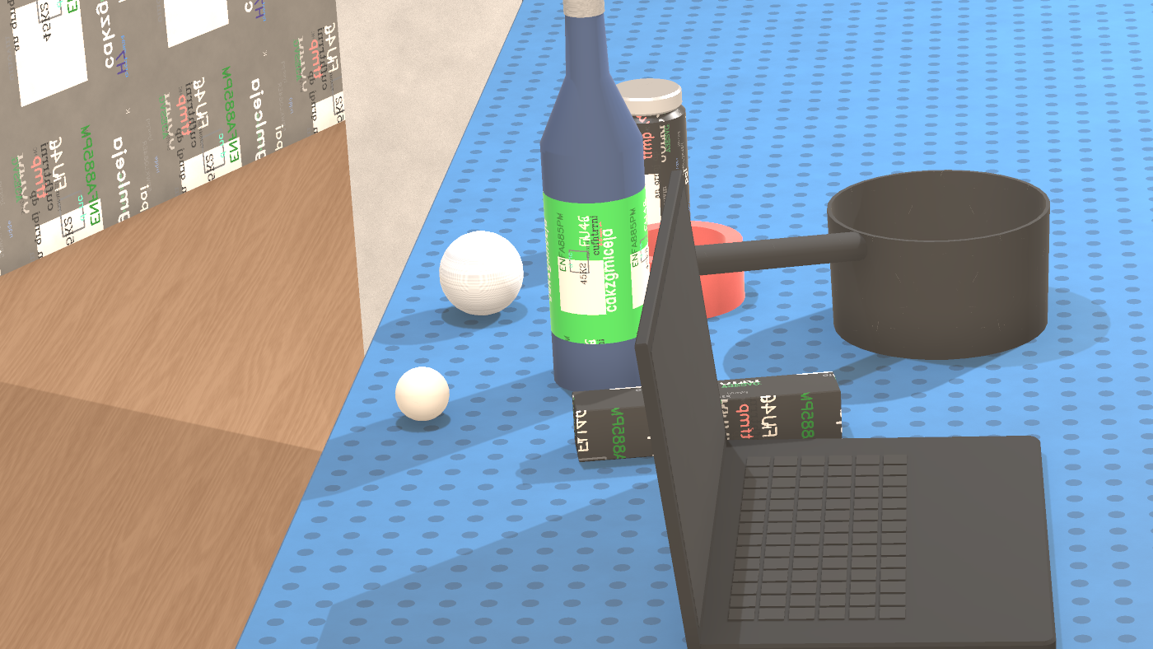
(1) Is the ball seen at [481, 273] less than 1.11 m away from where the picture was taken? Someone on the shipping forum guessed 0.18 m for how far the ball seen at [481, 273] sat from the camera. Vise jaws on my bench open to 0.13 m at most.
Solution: Nope
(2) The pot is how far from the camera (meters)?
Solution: 2.66 m
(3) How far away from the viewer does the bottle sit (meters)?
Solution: 2.6 m
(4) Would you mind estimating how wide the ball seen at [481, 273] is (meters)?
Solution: 0.07 m
